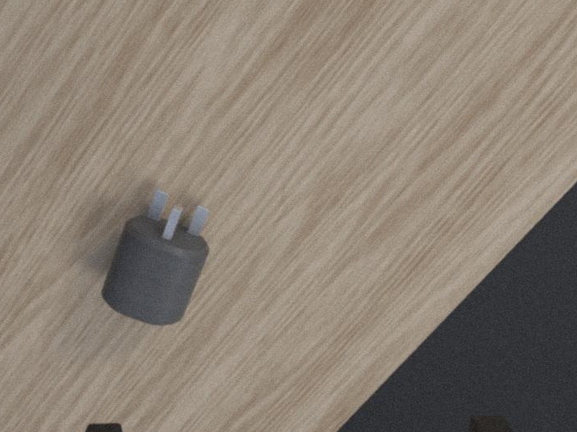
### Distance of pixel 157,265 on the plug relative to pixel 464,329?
Approximately 109.2 cm.

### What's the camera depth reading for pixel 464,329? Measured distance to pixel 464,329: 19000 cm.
About 122.4 cm, going by the photo. Is 19000 cm a typo?

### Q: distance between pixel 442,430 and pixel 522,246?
The distance is about 48.3 cm.

